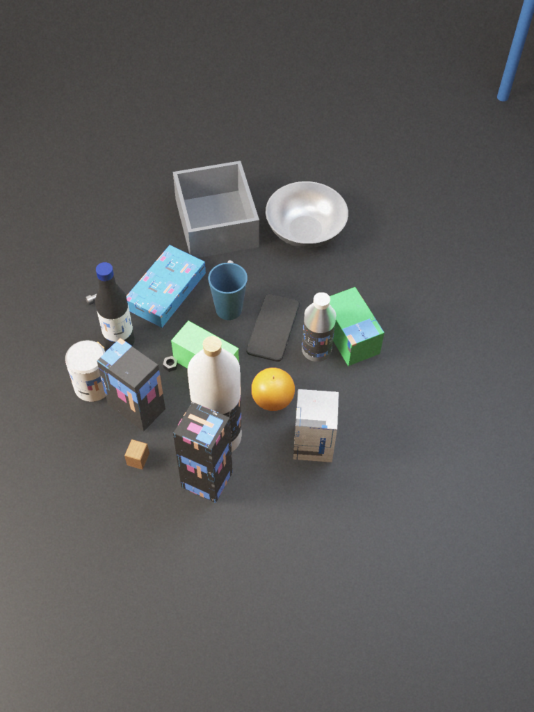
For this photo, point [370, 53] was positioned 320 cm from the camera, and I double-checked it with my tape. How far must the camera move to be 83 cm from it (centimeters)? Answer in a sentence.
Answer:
It works out to 237 cm.
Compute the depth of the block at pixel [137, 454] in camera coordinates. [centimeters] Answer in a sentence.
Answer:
The camera is 228 cm from the block at pixel [137, 454].
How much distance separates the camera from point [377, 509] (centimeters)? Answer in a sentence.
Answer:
The camera is 227 cm from point [377, 509].
